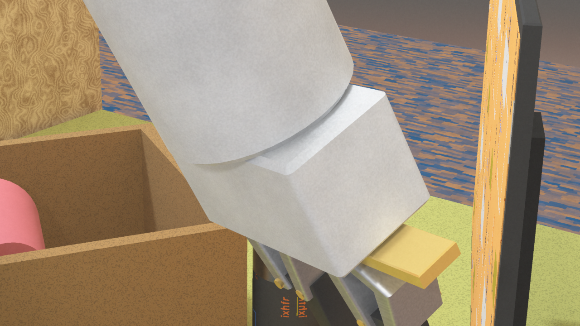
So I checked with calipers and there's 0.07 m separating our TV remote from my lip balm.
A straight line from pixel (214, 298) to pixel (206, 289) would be 0.01 m long.
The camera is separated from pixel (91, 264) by 0.8 m.
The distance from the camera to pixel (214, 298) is 0.85 m.
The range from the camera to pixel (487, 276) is 0.6 m.
